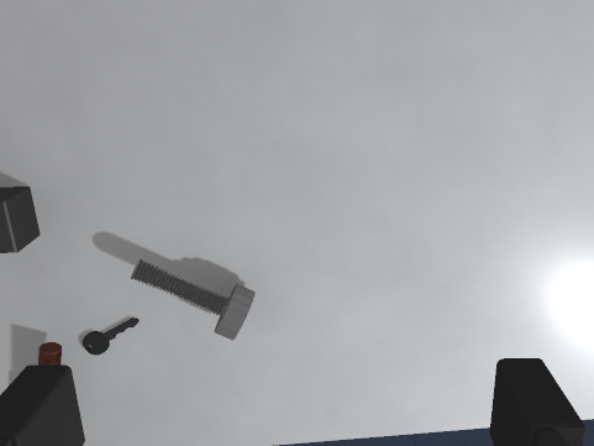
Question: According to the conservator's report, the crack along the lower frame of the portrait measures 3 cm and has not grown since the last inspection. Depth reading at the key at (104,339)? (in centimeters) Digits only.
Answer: 44.5

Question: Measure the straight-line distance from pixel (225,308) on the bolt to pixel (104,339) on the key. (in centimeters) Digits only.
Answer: 10.8

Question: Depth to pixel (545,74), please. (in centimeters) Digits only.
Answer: 37.1

